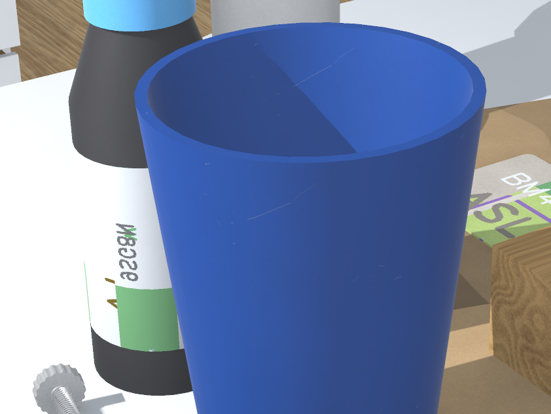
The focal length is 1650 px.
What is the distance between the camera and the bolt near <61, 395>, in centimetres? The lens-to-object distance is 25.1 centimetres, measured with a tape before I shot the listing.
25.1 centimetres
